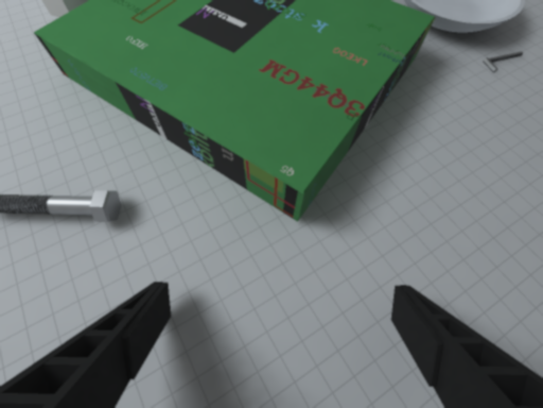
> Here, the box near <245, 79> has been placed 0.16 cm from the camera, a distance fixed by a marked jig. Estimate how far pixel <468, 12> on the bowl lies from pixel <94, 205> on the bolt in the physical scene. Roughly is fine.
That's roughly 0.31 m.
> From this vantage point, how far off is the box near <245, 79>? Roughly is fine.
It looks closer to 0.16 m, so I'd double-check that 0.16 cm.
